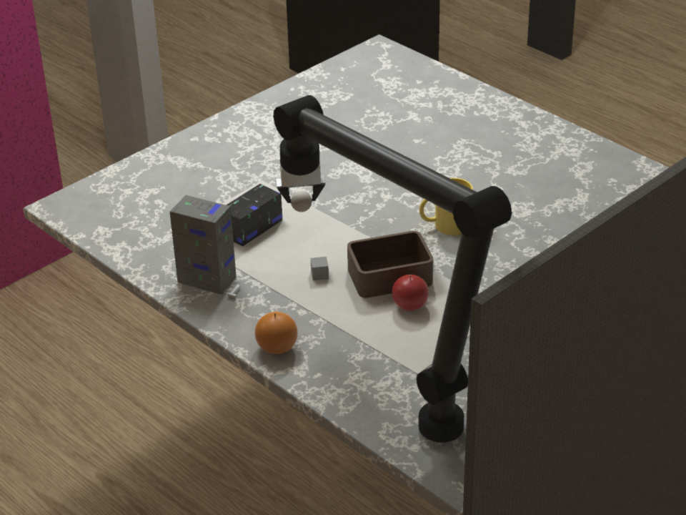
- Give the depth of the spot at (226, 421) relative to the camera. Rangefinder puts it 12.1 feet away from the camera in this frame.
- In camera coordinates, the spot at (226, 421) has a depth of 12.1 feet.
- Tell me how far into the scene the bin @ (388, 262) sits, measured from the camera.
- The range from the camera to the bin @ (388, 262) is 9.1 feet.
